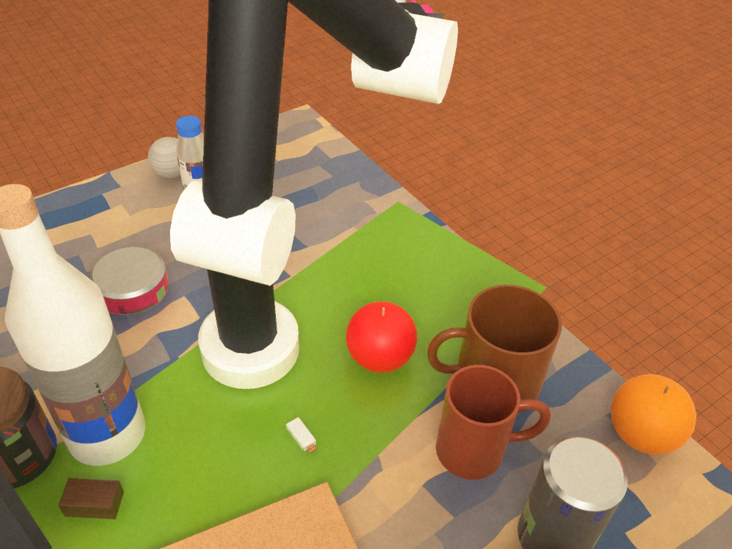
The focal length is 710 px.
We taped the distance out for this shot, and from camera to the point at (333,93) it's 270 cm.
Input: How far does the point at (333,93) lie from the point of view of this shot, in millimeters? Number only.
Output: 2700
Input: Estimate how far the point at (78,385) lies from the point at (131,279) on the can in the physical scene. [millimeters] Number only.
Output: 234
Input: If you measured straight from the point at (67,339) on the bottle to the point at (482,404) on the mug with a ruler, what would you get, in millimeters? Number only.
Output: 387
